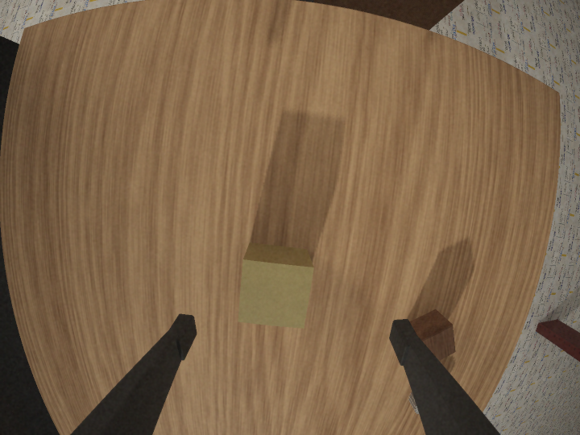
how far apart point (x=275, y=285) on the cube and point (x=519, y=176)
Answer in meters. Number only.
0.244
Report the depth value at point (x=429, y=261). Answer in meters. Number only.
0.221
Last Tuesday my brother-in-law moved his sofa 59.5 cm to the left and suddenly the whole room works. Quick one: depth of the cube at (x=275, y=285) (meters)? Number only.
0.173
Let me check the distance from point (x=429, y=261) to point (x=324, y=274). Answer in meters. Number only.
0.091
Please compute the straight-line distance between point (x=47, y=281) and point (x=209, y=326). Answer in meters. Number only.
0.175
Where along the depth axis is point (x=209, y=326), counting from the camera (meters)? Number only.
0.221
